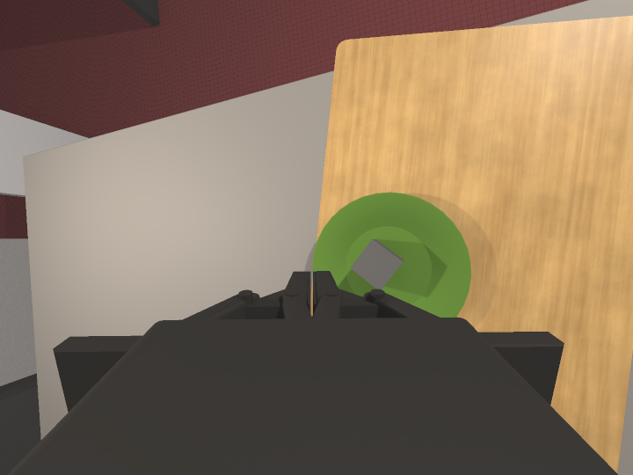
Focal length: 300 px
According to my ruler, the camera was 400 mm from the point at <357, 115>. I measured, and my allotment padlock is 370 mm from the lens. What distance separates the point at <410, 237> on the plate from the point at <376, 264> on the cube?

I get 64 mm.

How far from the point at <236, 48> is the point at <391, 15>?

711 mm

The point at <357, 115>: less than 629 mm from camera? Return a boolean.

True

